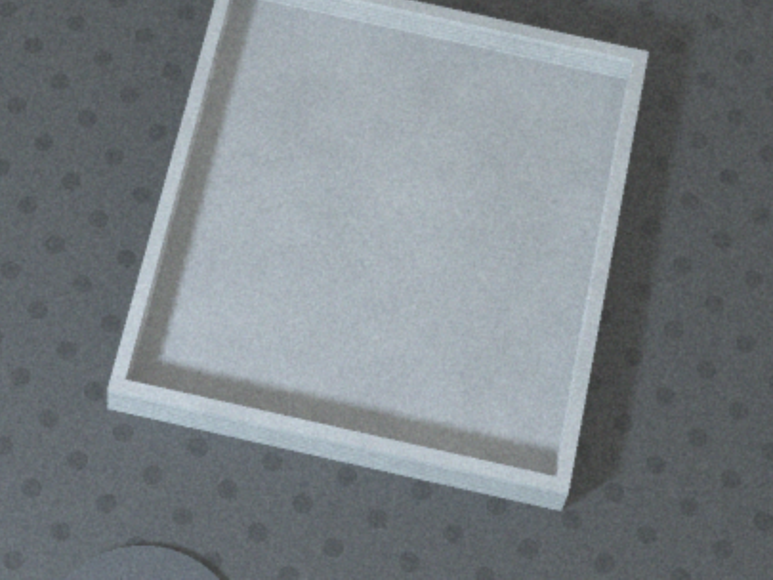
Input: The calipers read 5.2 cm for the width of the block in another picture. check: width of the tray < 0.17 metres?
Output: No.
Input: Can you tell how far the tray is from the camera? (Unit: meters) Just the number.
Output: 1.23
